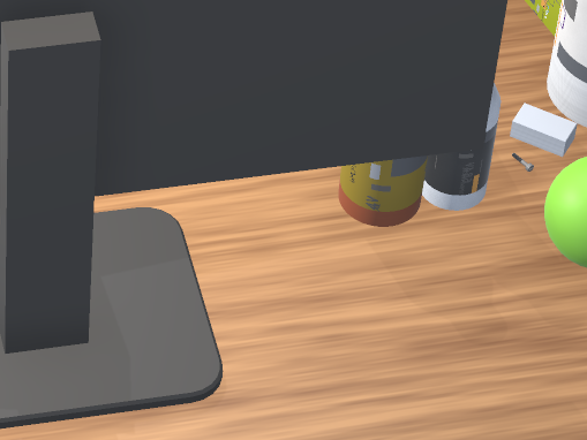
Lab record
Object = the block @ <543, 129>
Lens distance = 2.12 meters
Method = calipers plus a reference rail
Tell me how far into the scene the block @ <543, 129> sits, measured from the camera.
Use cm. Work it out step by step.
Distance from the camera = 212.0 cm (as stated)
Answer: 212.0 cm
